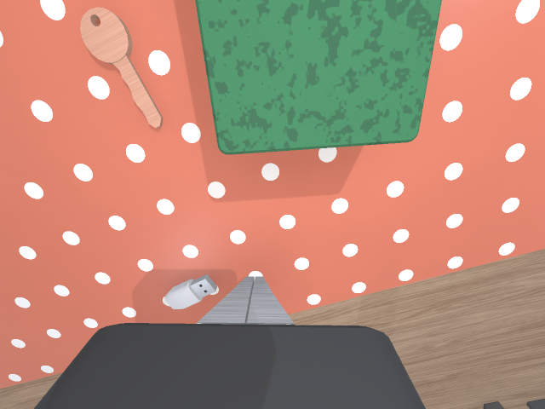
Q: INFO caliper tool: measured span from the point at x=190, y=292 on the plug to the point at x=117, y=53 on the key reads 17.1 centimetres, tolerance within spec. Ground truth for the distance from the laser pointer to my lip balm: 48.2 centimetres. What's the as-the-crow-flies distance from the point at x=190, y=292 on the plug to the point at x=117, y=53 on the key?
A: 17.1 centimetres
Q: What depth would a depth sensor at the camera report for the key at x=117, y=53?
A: 12.2 centimetres
